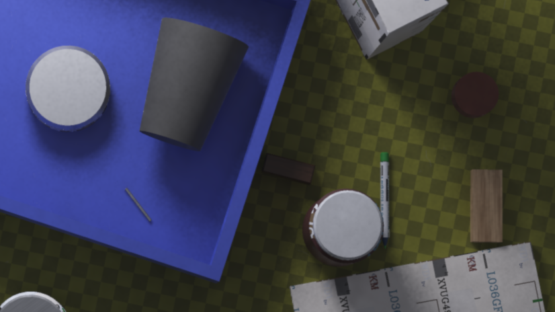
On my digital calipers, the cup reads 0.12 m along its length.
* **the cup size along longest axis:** 0.12 m.
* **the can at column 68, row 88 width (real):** 0.08 m.
